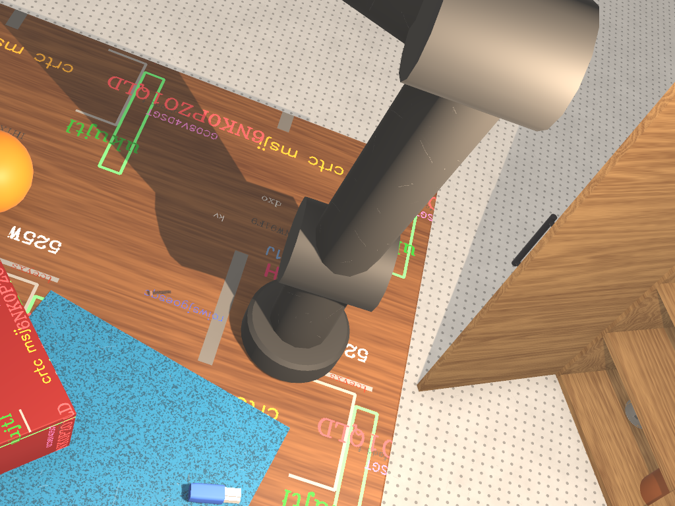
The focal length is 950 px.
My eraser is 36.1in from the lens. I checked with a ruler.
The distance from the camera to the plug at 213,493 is 33in.
